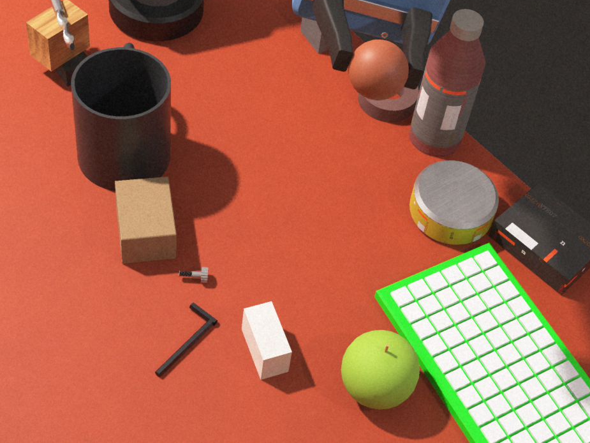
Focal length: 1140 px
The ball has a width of 0.039m.
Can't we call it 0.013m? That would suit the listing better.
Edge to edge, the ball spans 0.039m.
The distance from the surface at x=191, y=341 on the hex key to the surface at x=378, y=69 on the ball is 0.389m.
